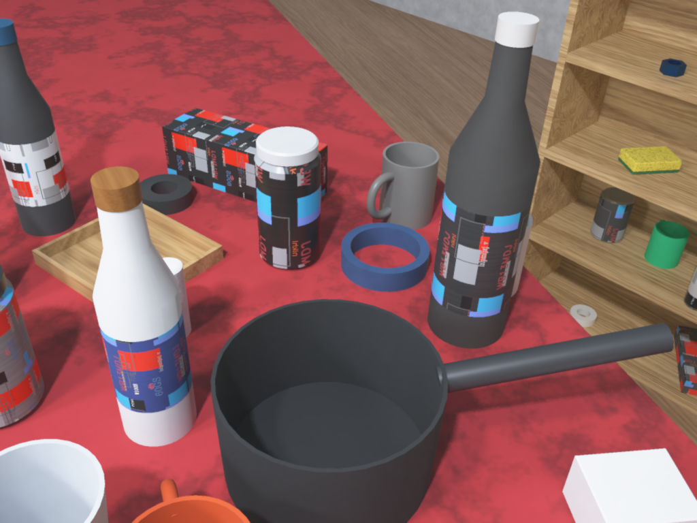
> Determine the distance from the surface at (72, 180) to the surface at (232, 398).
48.1 cm.
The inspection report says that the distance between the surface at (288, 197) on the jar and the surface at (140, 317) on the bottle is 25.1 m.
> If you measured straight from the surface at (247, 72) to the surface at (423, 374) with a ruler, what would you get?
80.8 cm.
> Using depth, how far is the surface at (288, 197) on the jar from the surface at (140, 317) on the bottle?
That 25.1 m doesn't fit this picture. I'd estimate 25.1 cm.
